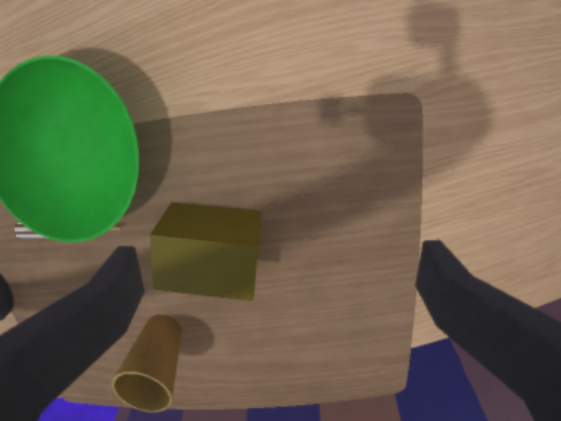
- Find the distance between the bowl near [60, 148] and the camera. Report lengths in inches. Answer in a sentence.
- The range from the camera to the bowl near [60, 148] is 14.1 inches.
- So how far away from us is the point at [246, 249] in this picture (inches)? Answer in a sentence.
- The camera is separated from the point at [246, 249] by 12.8 inches.
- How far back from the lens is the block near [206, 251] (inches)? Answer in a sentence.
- The range from the camera to the block near [206, 251] is 12.8 inches.
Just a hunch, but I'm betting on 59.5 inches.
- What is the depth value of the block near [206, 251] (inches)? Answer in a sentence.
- The depth of the block near [206, 251] is 12.8 inches.
